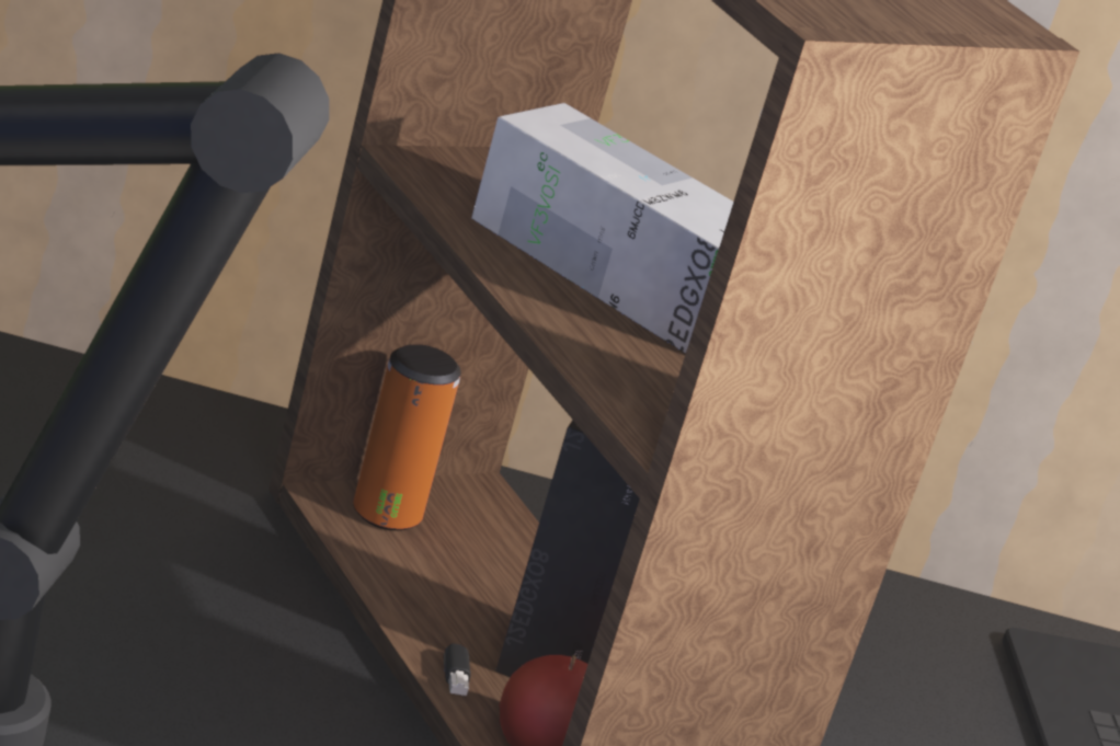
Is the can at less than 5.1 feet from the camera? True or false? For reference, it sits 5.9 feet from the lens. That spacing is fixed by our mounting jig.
false
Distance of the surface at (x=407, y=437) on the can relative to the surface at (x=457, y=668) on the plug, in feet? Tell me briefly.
0.6 feet
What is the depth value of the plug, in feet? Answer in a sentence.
The camera is 5.5 feet from the plug.
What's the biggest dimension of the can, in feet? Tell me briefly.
0.4 feet.
